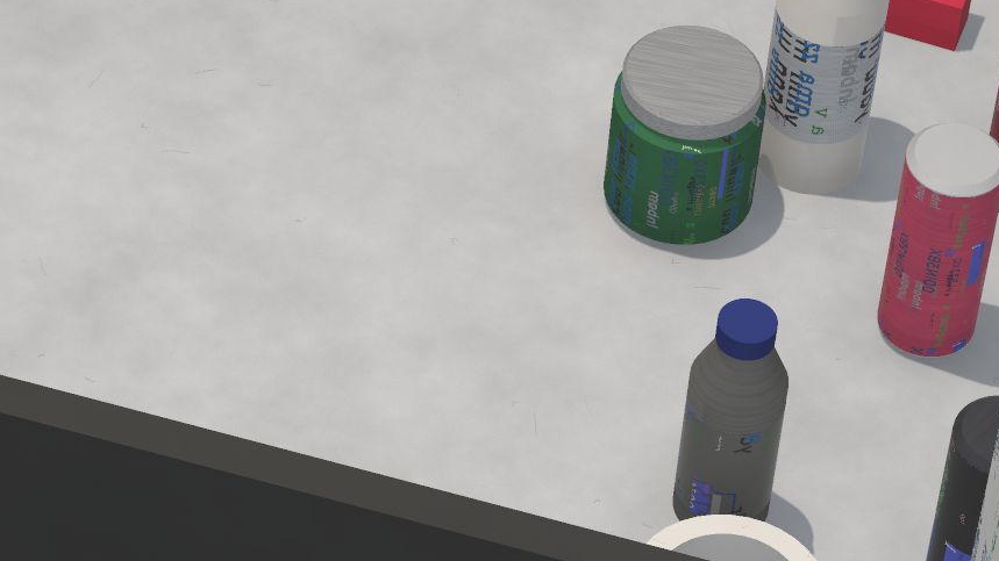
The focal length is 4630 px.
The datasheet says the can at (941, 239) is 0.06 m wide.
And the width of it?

0.06 m.

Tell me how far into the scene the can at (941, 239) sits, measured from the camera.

Around 2.79 m.

